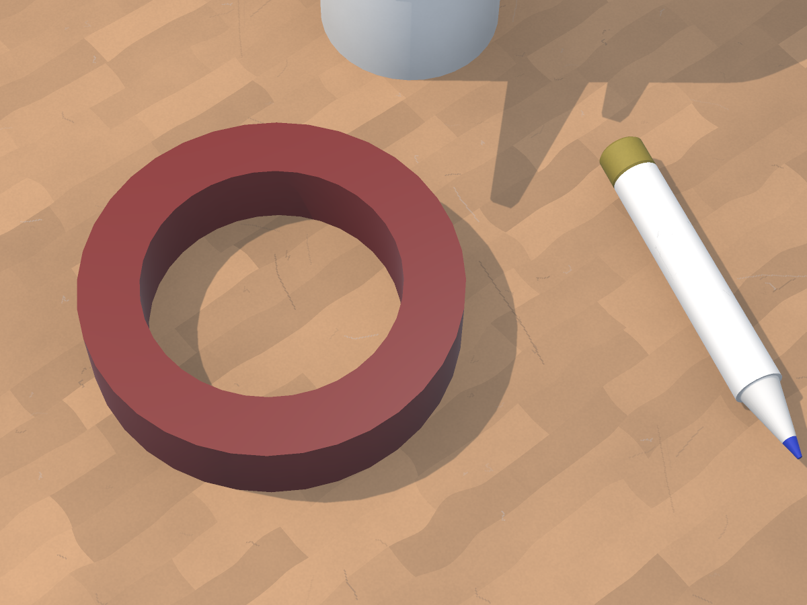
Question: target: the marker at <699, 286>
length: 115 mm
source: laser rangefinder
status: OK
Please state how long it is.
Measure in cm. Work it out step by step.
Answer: True size ≈ 11.5 cm (your figure)
There's nothing to calculate: the length is 11.5 cm.
